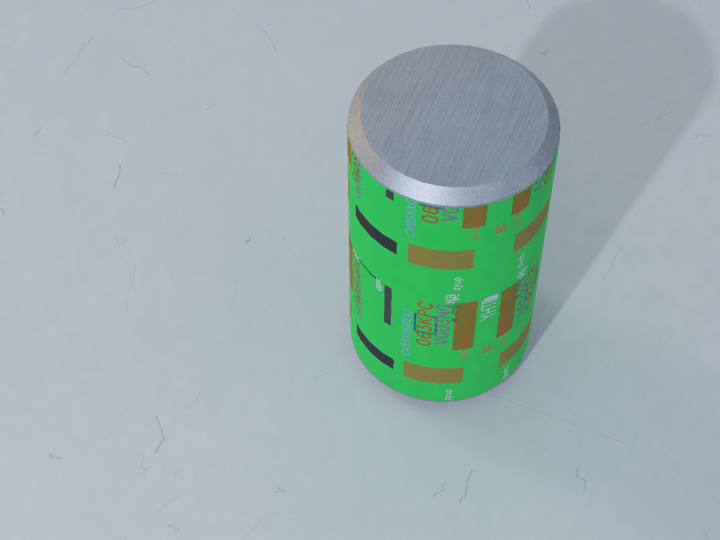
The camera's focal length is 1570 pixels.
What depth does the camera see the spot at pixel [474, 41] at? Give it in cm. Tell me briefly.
Somewhere near 66.8 cm.
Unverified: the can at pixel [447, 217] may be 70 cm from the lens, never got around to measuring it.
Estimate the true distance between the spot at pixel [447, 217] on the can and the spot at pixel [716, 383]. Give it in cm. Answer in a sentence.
My estimate is 15.2 cm.
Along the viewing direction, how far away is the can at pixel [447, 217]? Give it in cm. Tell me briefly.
Estimated at 47.2 cm.
